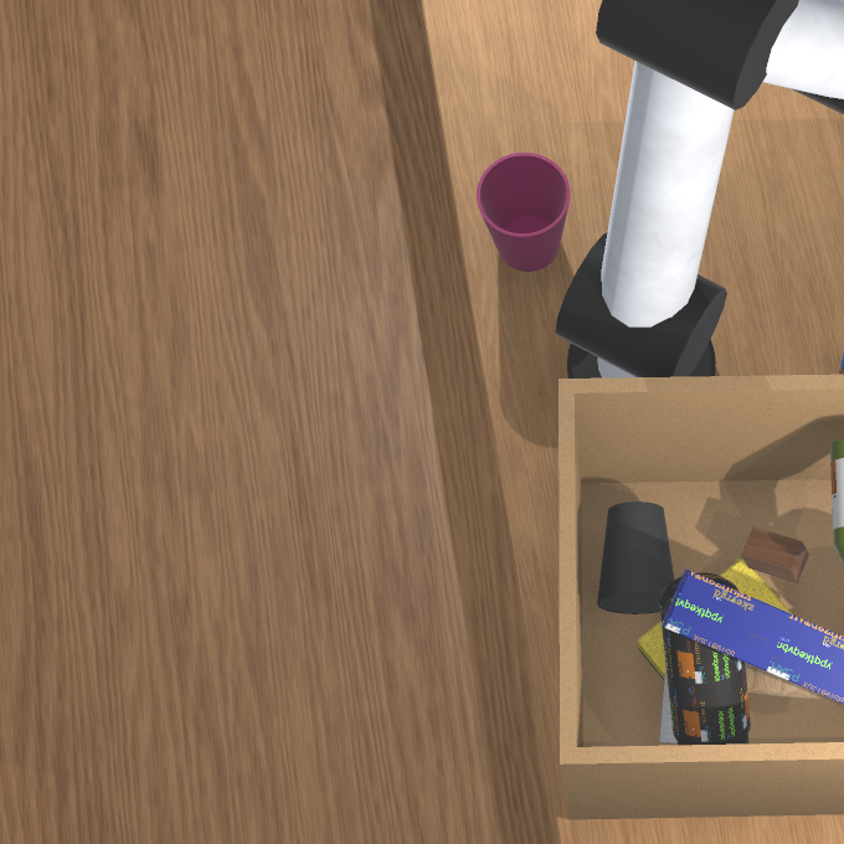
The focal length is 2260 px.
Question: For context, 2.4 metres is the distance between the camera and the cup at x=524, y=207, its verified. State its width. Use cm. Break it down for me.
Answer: Depth = 240.0 cm (your figure)
Endpoints: (480, 212), (566, 212)
Span in the image = 566 - 480 = 86 px
Physical span = depth × span in the image / focal length = 240.0 × 86 / 2260 = 9.1 cm
